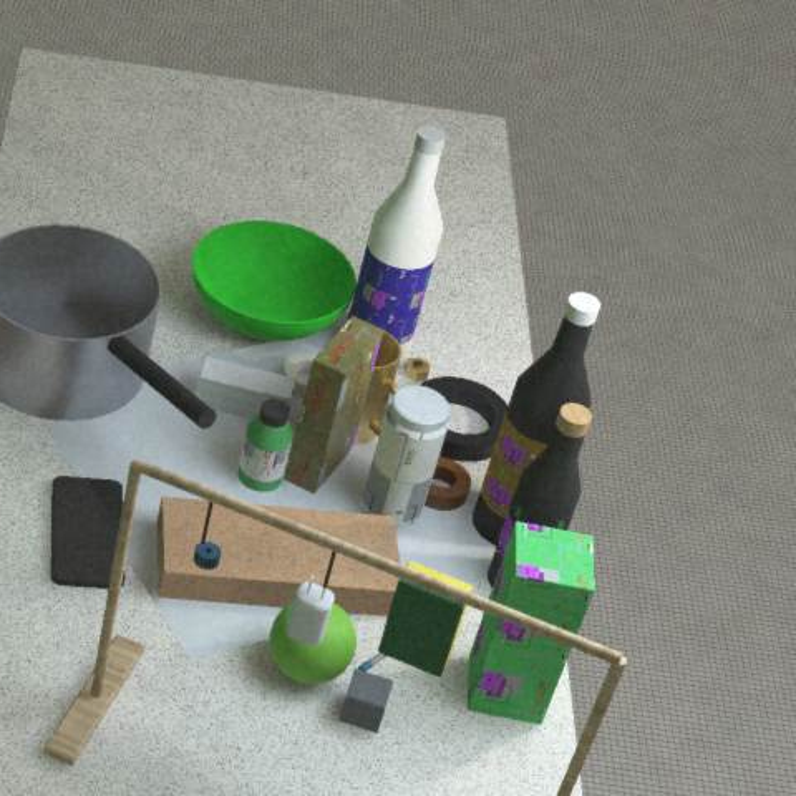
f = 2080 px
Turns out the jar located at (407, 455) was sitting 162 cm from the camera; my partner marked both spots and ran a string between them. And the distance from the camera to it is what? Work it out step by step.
Distance = 162.0 cm (given)
No estimate is needed, so the answer is 162.0 cm.
